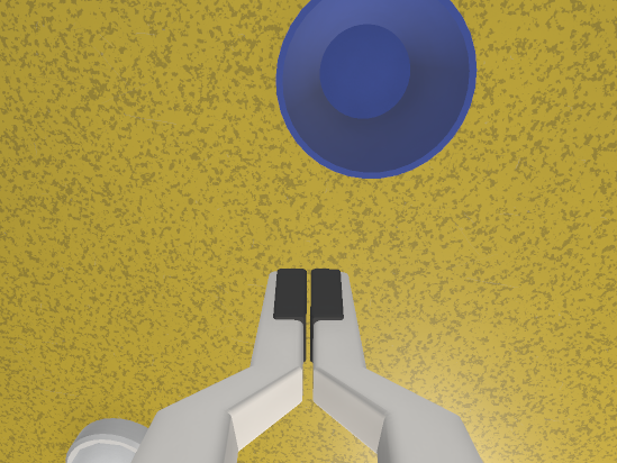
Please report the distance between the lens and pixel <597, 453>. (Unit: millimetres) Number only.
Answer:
370
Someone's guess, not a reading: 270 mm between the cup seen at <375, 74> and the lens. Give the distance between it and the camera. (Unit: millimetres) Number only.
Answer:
265
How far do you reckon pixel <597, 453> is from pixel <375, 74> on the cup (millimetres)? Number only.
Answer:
351
